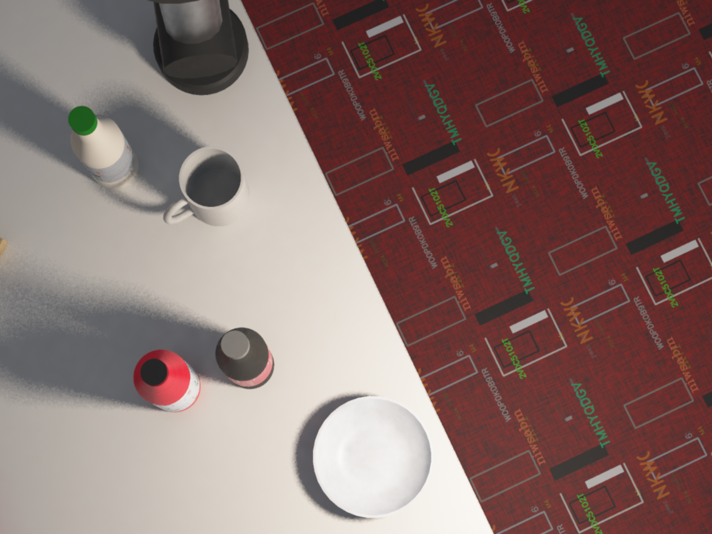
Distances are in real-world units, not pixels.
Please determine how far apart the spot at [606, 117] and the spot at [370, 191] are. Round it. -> 0.4 m.
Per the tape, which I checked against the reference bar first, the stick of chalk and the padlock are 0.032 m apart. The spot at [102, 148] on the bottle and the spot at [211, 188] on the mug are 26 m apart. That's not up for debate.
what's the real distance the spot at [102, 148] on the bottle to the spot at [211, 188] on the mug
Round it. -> 26 m can't be right. It looks like about 0.2 m.
